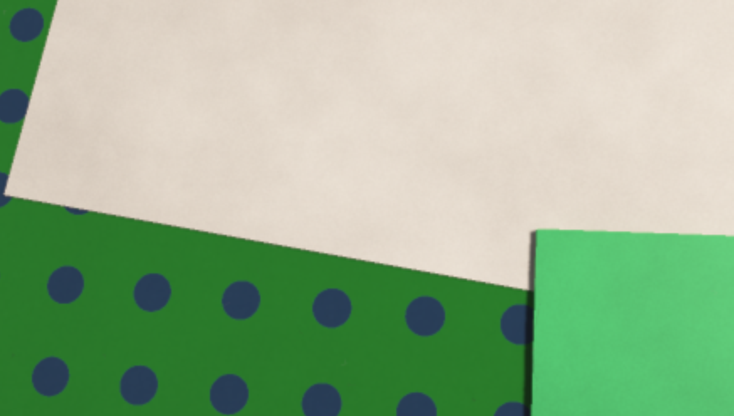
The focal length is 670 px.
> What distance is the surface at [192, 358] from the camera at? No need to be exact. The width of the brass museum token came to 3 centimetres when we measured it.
Close to 22 centimetres.
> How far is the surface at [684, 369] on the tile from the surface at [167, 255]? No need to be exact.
I'd say 17 centimetres.
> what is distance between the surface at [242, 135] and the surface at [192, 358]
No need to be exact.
I'd say 7 centimetres.
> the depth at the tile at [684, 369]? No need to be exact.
Approximately 19 centimetres.
